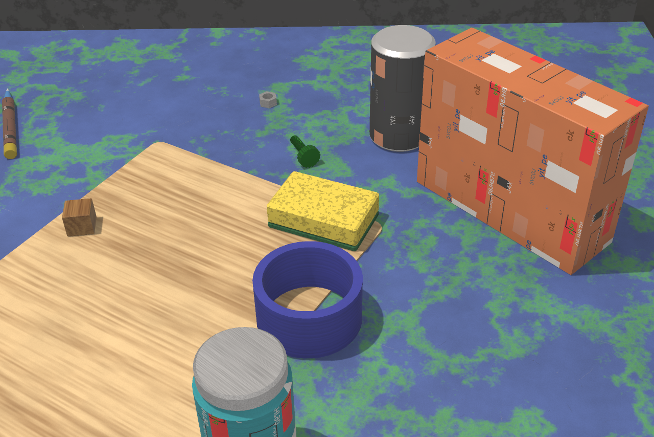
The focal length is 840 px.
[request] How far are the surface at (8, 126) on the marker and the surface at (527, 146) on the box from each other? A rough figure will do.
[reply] 57 centimetres
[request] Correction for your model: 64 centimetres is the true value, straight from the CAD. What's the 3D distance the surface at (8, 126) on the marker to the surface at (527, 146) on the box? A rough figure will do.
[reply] 64 centimetres
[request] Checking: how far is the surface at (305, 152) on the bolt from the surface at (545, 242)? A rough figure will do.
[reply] 30 centimetres
